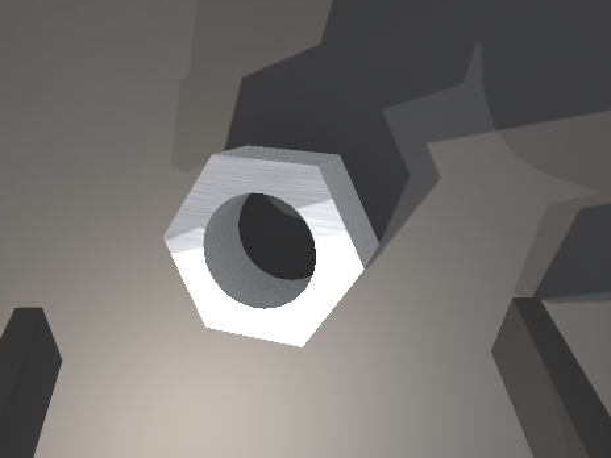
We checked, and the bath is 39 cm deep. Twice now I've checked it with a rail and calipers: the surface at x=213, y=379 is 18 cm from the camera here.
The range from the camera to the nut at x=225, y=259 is 15.5 cm.
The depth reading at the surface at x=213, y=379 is 18 cm.
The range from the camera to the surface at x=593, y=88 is 13.5 cm.
